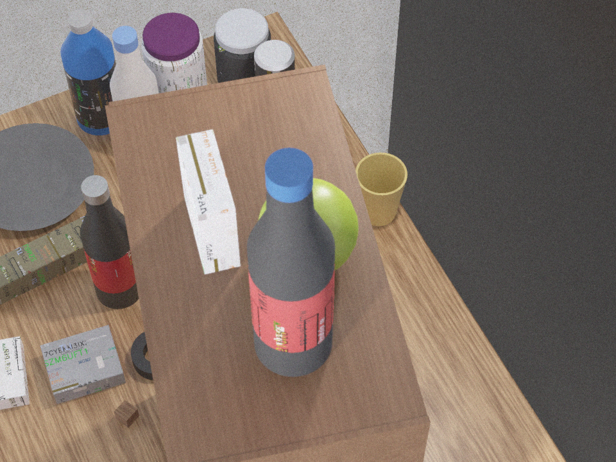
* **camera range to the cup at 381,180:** 173.1 cm
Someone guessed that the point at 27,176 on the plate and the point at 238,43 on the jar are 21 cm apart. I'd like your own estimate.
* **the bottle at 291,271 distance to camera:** 87.4 cm
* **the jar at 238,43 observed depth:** 176 cm
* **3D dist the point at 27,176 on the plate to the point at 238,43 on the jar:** 33.5 cm
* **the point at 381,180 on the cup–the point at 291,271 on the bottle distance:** 86.9 cm
